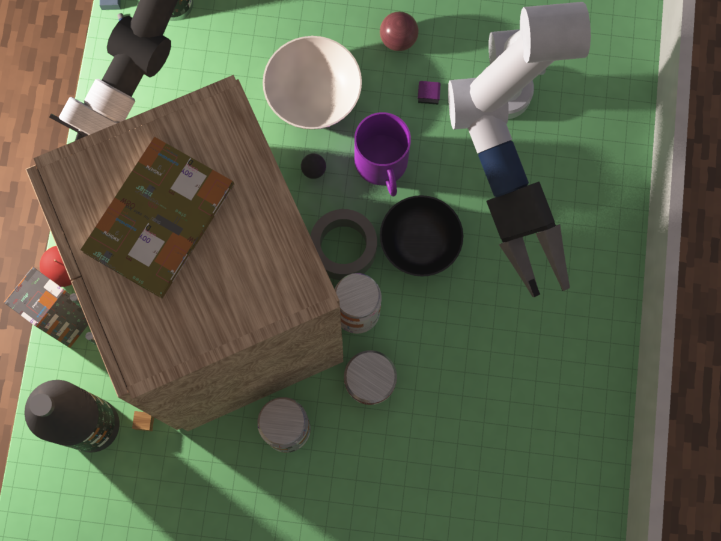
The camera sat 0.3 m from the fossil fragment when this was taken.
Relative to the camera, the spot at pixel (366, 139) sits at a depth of 1.9 m.
